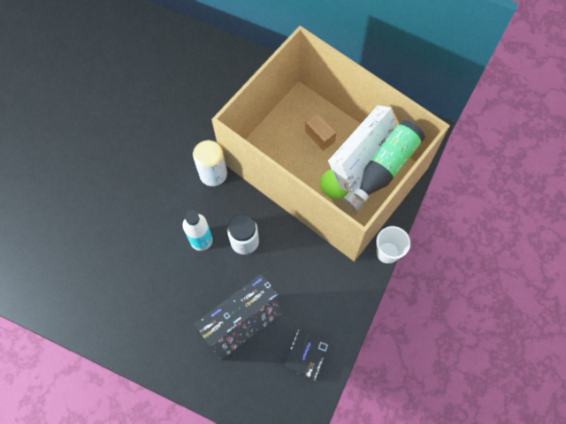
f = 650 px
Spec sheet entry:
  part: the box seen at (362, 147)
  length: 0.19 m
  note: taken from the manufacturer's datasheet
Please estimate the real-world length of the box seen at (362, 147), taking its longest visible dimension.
0.19 m
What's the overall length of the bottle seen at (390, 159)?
0.19 m
